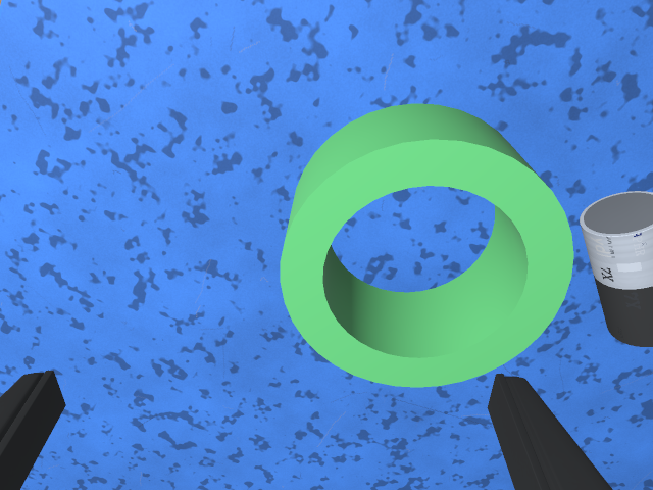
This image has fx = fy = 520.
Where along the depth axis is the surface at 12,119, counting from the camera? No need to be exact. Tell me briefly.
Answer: I'd say 22 centimetres.
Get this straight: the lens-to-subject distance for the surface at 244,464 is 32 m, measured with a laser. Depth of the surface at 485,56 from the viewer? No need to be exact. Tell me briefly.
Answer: Approximately 20 centimetres.
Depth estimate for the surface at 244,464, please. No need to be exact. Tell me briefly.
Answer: About 32 centimetres, going by the photo. Is 32 m a typo?
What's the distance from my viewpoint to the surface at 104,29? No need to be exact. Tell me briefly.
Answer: The surface at 104,29 sits about 20 centimetres away.
